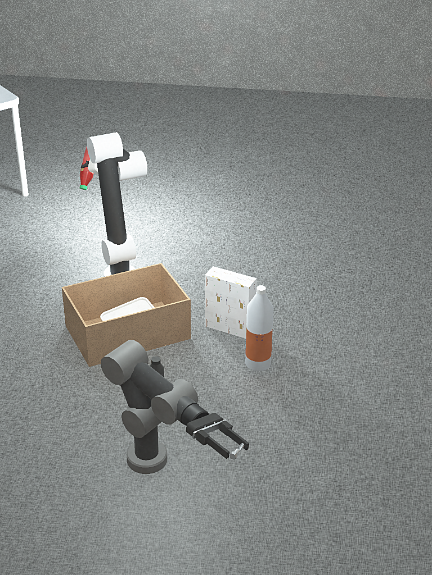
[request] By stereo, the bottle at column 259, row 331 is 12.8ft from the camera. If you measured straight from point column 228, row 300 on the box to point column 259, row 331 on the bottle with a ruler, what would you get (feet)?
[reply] ~1ft
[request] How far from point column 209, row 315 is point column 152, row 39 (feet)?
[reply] ~9.9ft
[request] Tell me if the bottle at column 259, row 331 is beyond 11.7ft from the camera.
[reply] Yep
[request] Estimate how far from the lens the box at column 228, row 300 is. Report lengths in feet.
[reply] ~13.6ft
